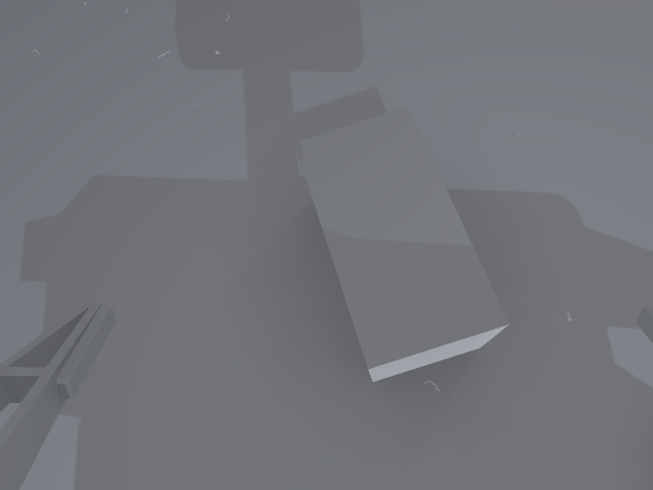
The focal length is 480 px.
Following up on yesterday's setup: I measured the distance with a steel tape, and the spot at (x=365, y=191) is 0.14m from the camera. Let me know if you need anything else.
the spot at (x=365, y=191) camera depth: 0.14m
